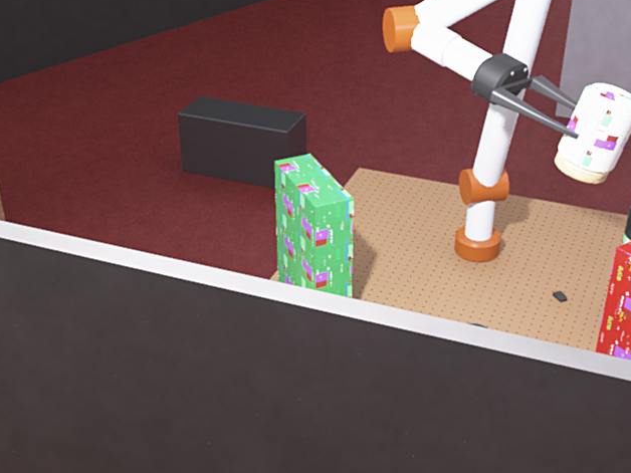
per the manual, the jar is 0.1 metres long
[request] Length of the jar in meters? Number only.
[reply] 0.1
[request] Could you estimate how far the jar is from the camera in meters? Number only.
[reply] 1.02
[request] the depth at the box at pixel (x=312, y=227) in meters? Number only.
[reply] 1.2
